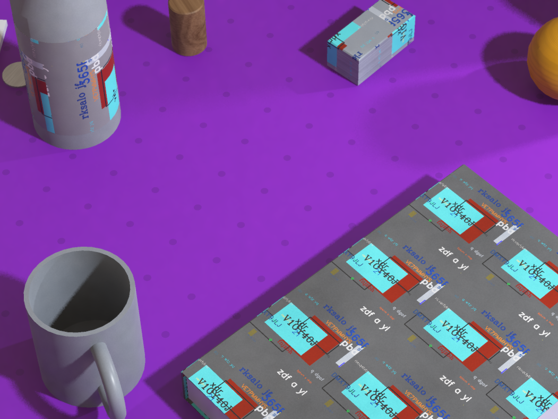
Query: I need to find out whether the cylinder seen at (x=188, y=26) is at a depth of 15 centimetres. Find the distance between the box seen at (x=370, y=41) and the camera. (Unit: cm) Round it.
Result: ~119 centimetres.
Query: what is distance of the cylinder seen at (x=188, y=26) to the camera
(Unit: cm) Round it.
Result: ~119 centimetres.
